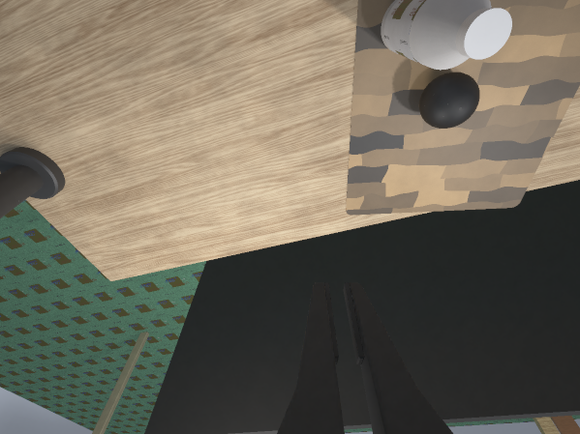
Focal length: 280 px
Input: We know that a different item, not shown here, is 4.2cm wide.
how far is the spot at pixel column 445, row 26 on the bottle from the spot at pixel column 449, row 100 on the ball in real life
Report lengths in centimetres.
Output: About 13.2cm.
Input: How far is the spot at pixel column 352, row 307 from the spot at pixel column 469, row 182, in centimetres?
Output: About 46.1cm.
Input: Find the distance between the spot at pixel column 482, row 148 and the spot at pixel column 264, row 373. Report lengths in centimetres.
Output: About 65.3cm.
